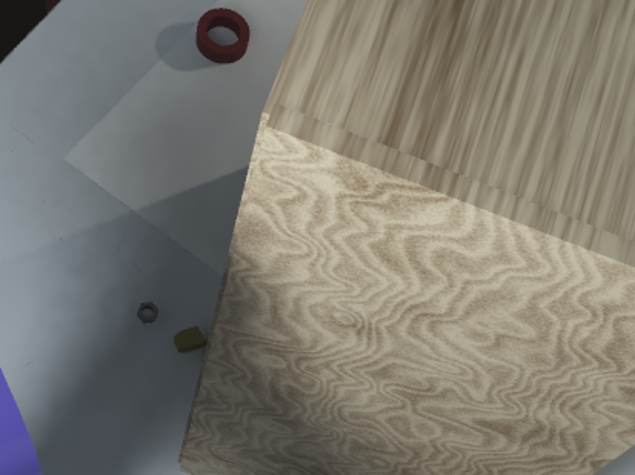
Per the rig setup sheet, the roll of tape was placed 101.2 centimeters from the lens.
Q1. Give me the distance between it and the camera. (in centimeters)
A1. 101.2 centimeters

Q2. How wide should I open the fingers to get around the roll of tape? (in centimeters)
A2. 3.7 centimeters

